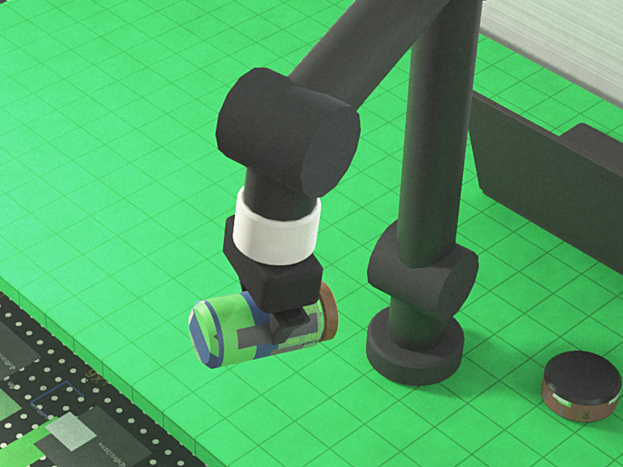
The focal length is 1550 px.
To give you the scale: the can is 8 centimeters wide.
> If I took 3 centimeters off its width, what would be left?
5 centimeters
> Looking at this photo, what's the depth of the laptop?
170 centimeters
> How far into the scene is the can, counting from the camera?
160 centimeters
